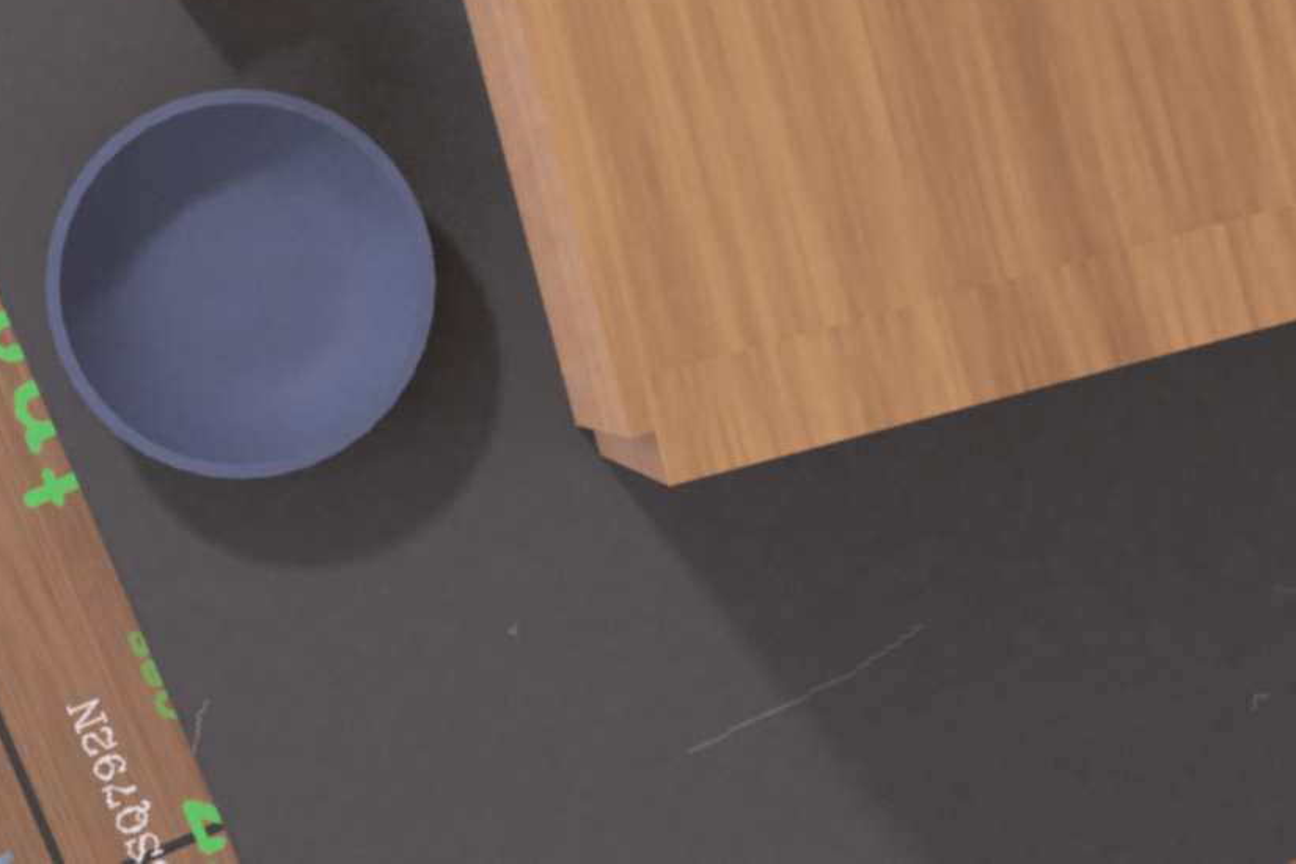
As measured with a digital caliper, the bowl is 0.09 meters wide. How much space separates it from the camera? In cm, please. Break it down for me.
Actual size ≈ 9.0 cm (your figure)
Edge pixels: (103, 420), (377, 146)
Size in pixels = √((377 − 103)² + (420 − 146)²) = 387 px
Focal length ≈ 5920 px
Depth = focal length × actual size / size in pixels = 5920 × 9.0 / 387 = 137.7 cm
